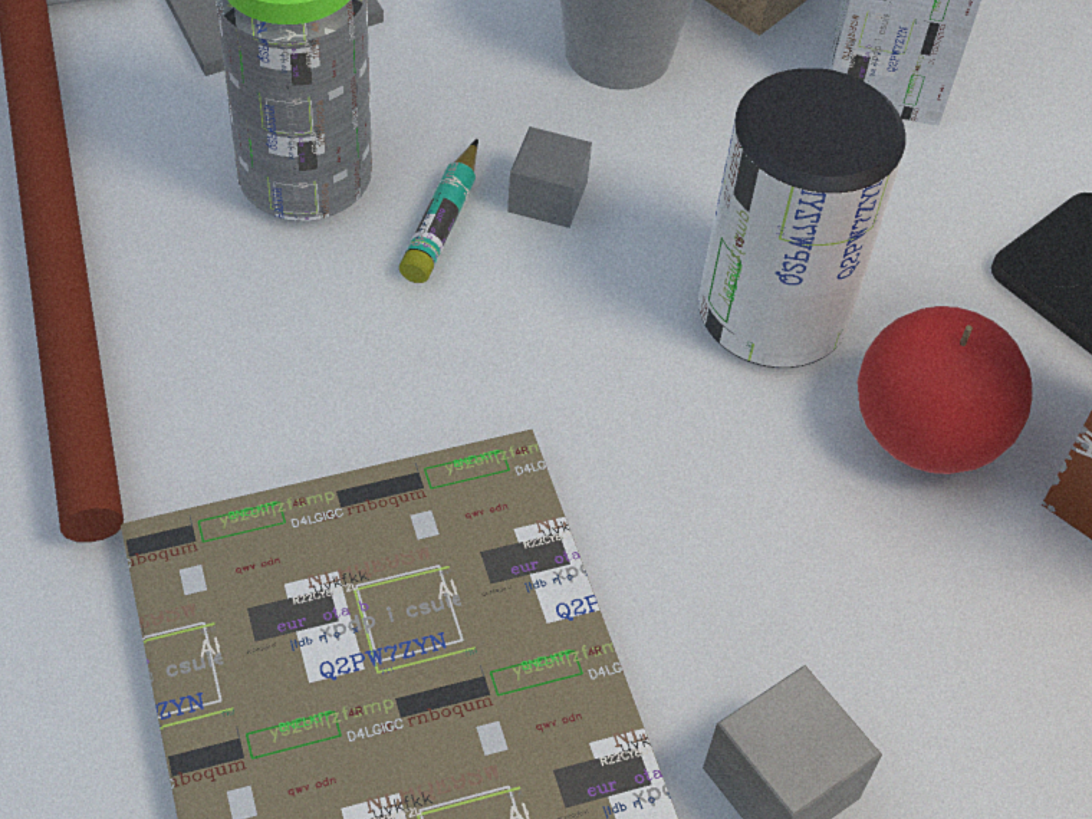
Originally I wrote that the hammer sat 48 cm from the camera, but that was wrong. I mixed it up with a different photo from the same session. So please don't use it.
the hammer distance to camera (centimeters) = 78.1
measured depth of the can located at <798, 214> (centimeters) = 67.6
